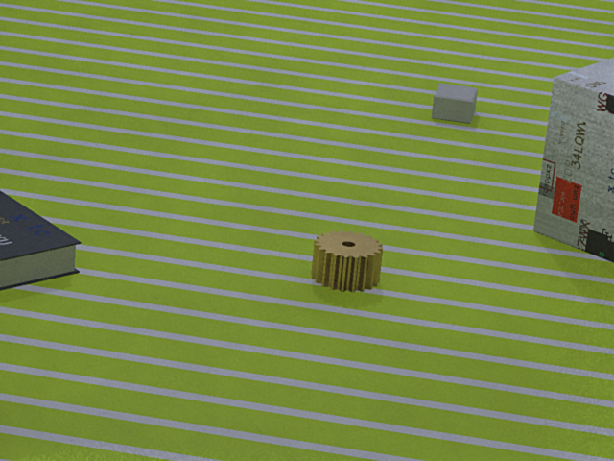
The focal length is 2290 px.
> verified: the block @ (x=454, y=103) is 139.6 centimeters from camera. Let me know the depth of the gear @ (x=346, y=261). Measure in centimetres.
114.5
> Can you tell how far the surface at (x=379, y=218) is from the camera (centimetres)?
124.6
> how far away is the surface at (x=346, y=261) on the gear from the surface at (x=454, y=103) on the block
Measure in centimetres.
27.7
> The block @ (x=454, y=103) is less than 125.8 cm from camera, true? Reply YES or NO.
NO
